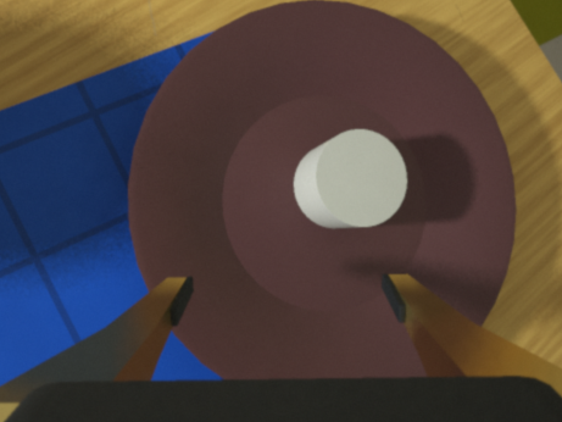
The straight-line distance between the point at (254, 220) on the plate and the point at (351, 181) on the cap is 0.046 m.
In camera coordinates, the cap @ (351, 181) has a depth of 0.181 m.
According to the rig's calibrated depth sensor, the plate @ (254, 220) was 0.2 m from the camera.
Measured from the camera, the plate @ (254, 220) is 0.2 m away.
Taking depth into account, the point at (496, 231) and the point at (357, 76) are 0.092 m apart.
